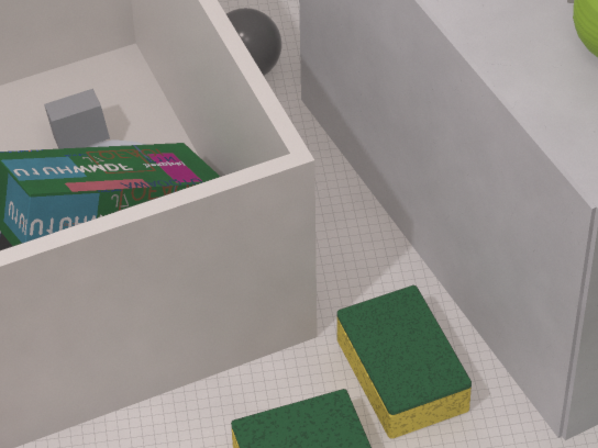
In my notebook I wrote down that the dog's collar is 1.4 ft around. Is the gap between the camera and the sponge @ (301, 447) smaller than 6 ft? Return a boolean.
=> true
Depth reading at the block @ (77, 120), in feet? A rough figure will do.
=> 6 ft
